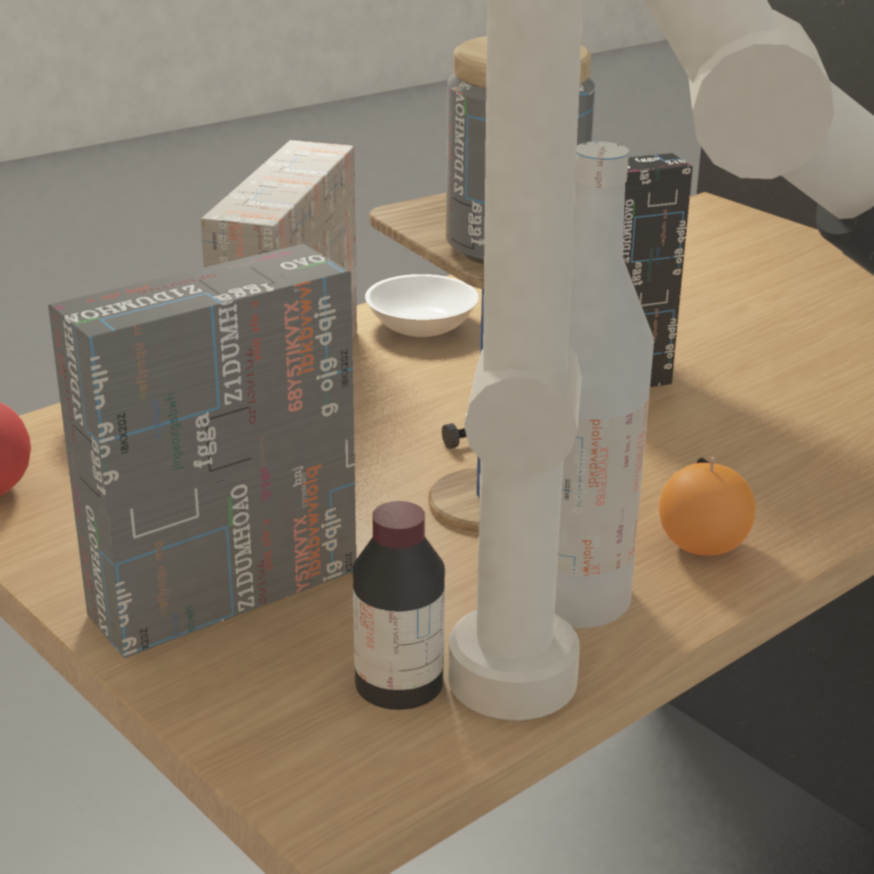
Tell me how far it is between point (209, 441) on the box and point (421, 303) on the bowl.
51.9 centimetres
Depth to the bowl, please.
137 centimetres
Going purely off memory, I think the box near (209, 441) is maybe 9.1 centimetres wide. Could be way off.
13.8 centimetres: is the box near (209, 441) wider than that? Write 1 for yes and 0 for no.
1
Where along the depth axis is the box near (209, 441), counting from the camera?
88.1 centimetres
